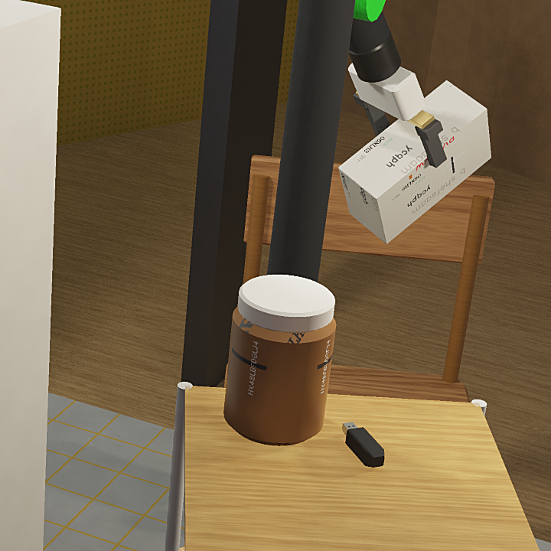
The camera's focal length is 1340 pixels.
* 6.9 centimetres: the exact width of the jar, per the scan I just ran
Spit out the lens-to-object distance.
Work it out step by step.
Actual size ~ 6.9 cm (given)
Edges: (229, 354), (330, 366)
Size in the image = sqrt((330 - 229)**2 + (366 - 354)**2) = 102 px
Distance = focal length * actual size / size in the image = 1340 * 6.9 / 102 = 90.6 cm
